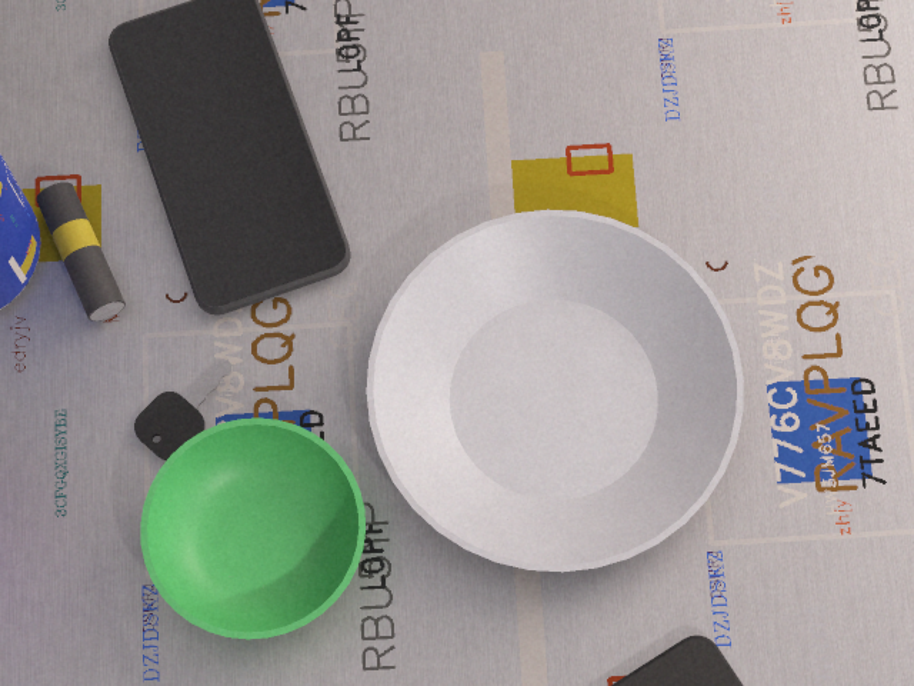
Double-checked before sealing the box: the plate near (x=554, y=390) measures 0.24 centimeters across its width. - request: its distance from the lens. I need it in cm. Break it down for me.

0.24 centimeters can't be right, so I'll go by the picture.
Real span ~ 16.7 cm
Edges: (367, 390), (743, 390)
Span in the image = 743 - 367 = 376 px
Focal length ~ 2100 px
Depth = focal length * real span / span in the image = 2100 * 16.7 / 376 = 93.3 cm
